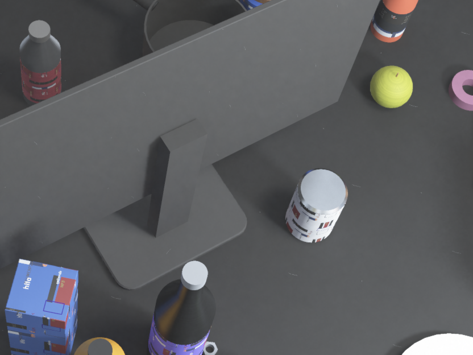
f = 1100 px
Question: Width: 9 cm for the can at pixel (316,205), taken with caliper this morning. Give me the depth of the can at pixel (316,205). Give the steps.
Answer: Actual size = 9.0 cm (as stated)
Edges: (292, 195), (339, 215)
Apparent size = √((339 - 292)² + (215 - 195)²) = 51 px
Distance = focal length · actual size / apparent size = 1100 · 9.0 / 51 = 194.1 cm
